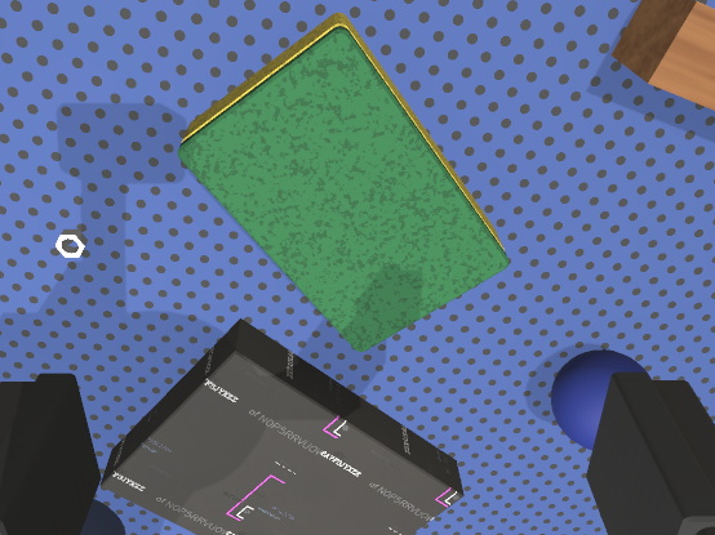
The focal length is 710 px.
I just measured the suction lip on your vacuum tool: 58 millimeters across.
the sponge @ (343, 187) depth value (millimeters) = 241
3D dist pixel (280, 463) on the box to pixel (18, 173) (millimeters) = 159
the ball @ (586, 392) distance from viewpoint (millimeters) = 287
